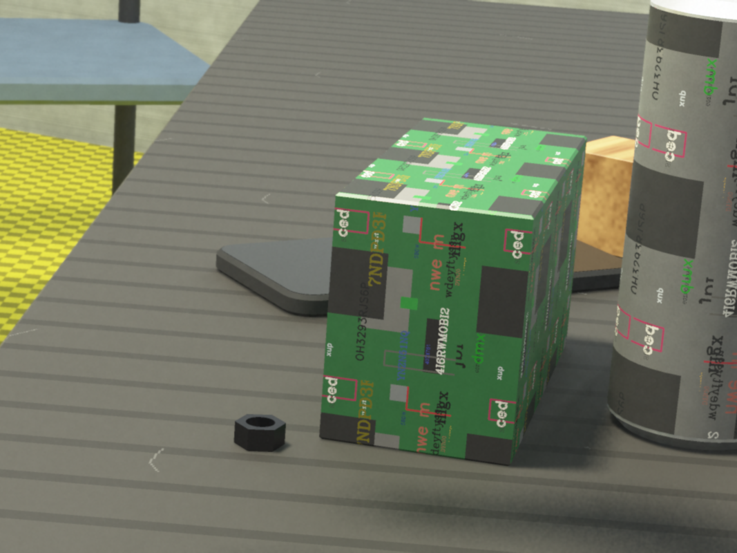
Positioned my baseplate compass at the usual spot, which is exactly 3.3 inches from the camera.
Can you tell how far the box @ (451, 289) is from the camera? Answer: ~22.3 inches
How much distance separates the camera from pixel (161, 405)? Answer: ~23.9 inches
